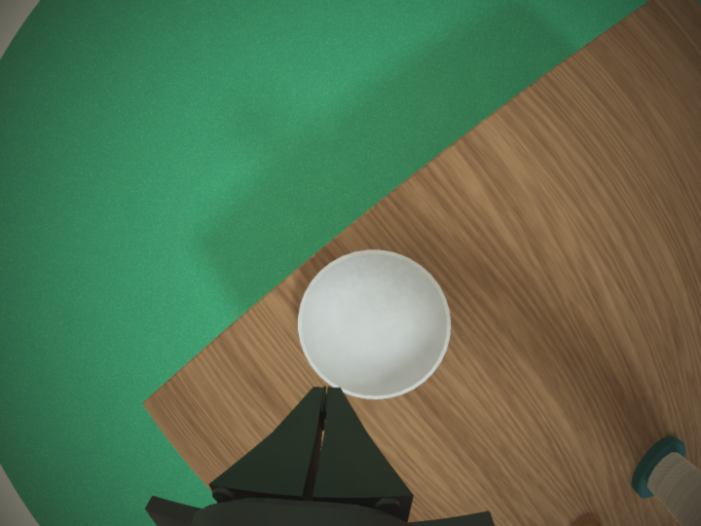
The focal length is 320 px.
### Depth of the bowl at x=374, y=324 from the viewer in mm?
278

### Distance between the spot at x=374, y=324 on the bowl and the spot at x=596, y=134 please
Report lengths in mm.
297

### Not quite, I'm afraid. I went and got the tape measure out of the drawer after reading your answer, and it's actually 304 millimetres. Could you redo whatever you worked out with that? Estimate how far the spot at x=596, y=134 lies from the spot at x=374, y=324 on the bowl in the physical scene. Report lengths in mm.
304

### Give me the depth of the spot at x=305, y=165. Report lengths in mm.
929

